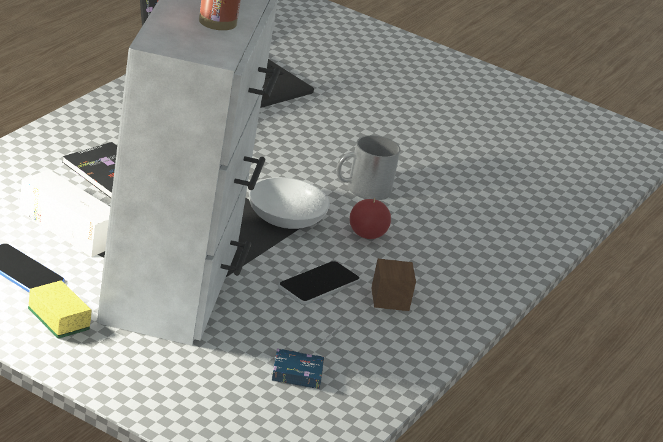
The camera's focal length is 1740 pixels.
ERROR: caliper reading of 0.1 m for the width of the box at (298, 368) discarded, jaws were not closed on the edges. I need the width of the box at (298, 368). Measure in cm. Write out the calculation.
Distance from the camera ≈ 286.1 cm
Edge pixels: (274, 364), (321, 372)
Apparent size = √((321 - 274)² + (372 - 364)²) = 48 px
True size = distance from the camera × apparent size / focal length = 286.1 × 48 / 1740 = 7.9 cm
